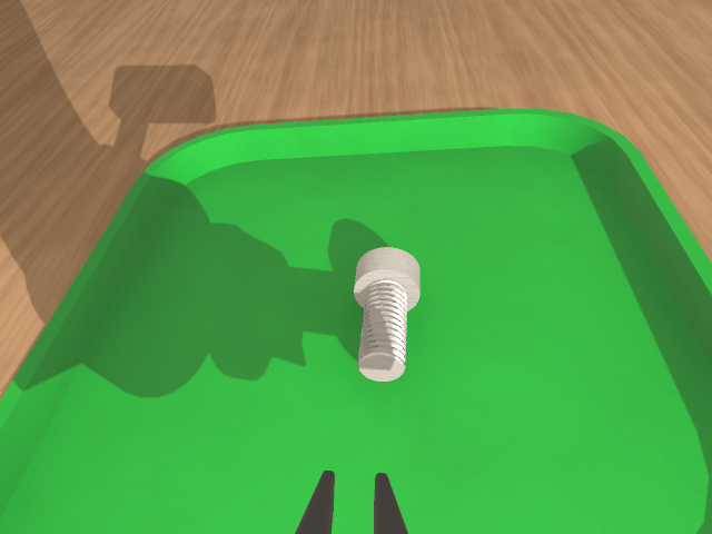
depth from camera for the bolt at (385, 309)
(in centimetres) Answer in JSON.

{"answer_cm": 18.8}

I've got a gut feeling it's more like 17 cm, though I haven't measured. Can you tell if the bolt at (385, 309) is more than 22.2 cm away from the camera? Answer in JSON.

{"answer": false}

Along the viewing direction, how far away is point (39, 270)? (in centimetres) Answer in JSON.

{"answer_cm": 25.9}

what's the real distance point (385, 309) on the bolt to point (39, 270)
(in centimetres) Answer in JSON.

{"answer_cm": 17.7}

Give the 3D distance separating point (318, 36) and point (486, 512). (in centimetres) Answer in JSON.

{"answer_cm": 40.8}

